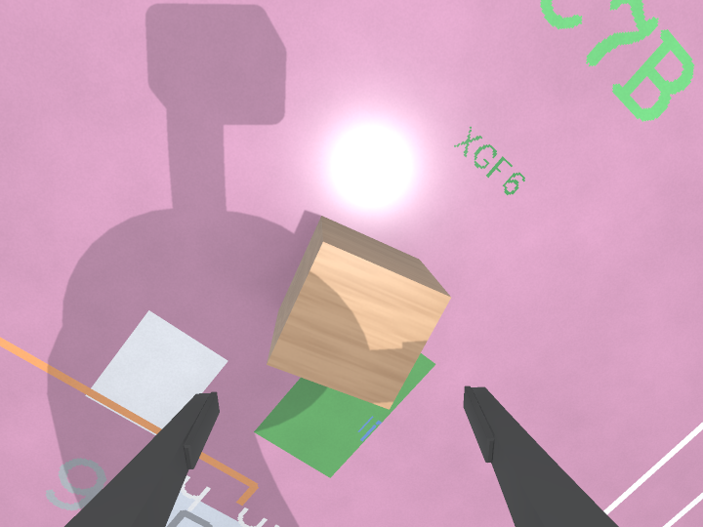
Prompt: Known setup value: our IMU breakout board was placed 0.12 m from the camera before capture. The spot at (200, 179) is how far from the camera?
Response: 0.146 m.

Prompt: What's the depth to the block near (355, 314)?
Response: 0.121 m.

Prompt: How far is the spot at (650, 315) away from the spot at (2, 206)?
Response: 0.244 m.

